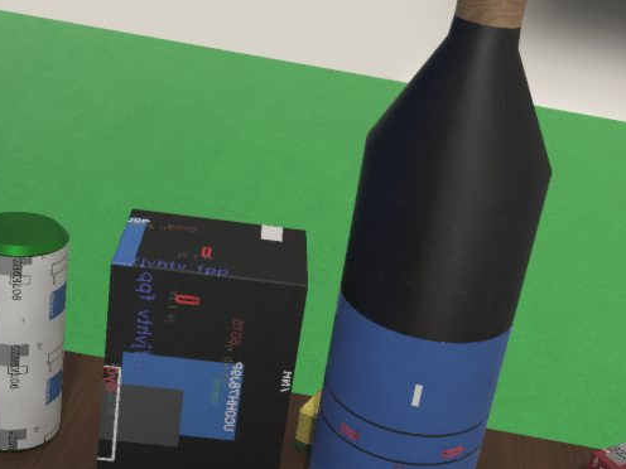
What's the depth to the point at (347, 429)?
I'd estimate 47.9 centimetres.

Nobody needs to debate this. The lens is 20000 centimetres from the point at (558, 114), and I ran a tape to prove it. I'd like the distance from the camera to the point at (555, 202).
Maybe 353.6 centimetres.

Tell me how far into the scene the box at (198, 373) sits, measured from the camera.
48.8 centimetres.

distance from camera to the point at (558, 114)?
Roughly 472.4 centimetres. The 20000 centimetres figure must have the wrong number or unit.

